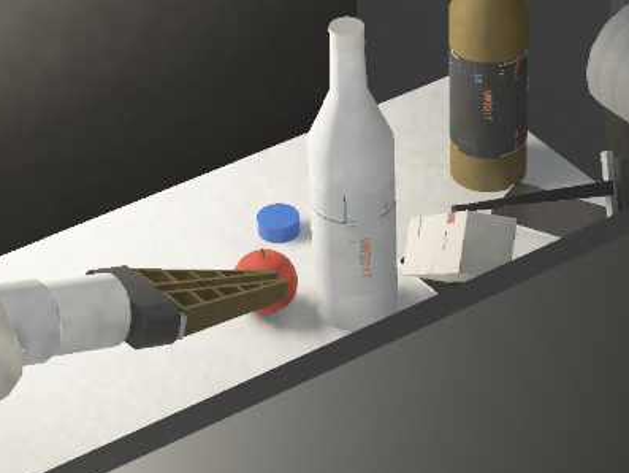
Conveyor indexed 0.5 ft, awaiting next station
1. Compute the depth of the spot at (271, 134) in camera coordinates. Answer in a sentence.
The spot at (271, 134) sits 9 ft from the camera.
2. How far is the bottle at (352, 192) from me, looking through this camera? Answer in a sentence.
The z-distance from the camera to the bottle at (352, 192) is 7 ft.
